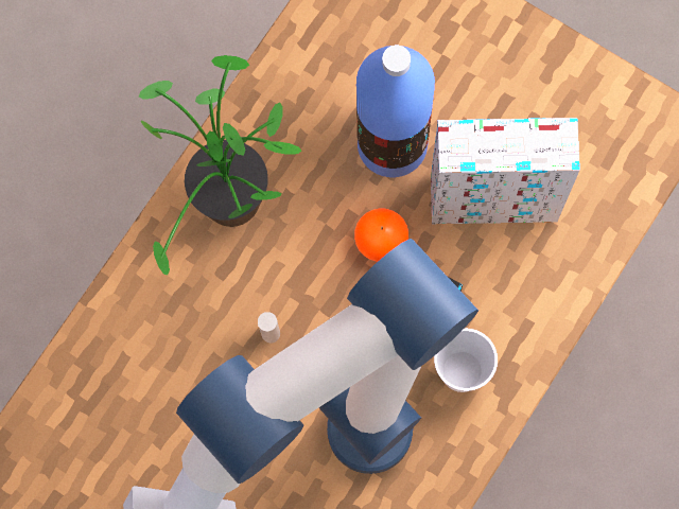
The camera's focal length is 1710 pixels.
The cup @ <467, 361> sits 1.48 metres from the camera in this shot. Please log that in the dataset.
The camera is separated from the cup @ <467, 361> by 1.48 metres.
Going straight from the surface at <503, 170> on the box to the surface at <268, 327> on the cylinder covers 0.24 metres.
